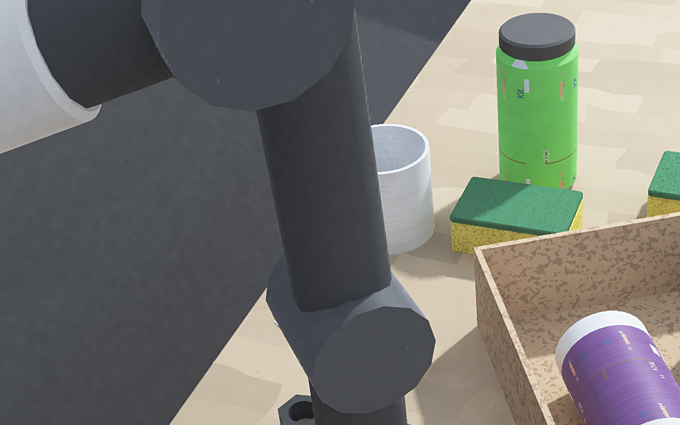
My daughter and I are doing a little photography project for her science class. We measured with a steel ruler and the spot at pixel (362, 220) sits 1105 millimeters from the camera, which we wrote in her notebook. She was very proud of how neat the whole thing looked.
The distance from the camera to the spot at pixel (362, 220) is 1105 millimeters.
